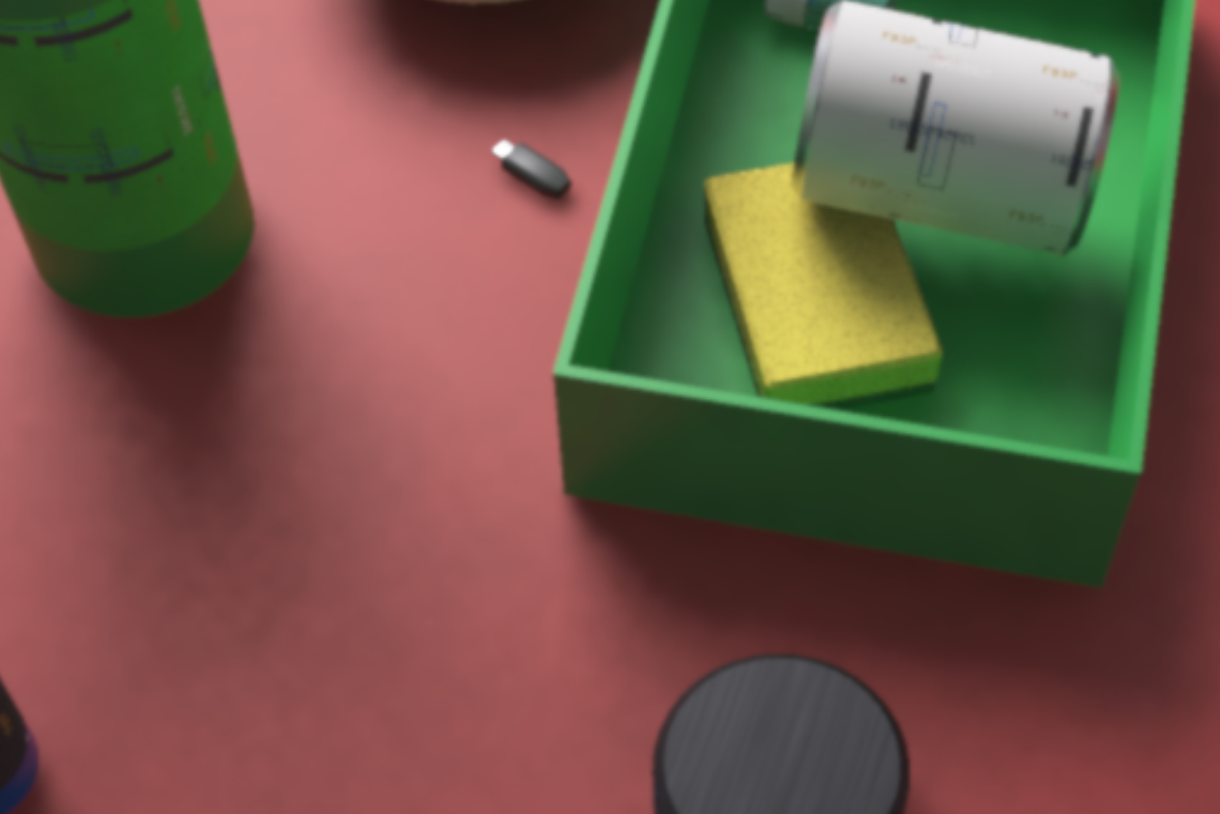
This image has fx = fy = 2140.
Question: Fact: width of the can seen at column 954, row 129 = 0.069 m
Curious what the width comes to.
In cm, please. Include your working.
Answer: Physical size = 6.9 cm (as stated)
No estimate is needed, so the answer is 6.9 cm.
